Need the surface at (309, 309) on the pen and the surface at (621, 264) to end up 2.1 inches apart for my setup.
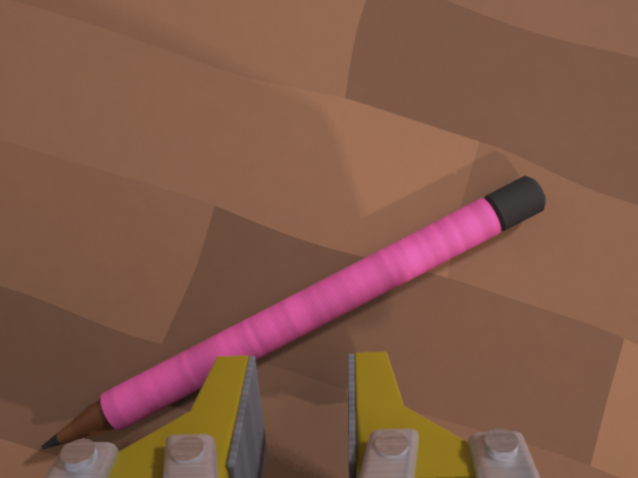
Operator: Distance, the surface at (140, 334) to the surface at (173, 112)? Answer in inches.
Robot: Around 1.8 inches.
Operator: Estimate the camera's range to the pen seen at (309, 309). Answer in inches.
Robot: Around 4.9 inches.
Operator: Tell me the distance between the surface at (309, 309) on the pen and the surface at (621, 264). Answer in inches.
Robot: Around 2.6 inches.
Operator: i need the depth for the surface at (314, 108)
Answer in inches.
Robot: Around 5.2 inches.
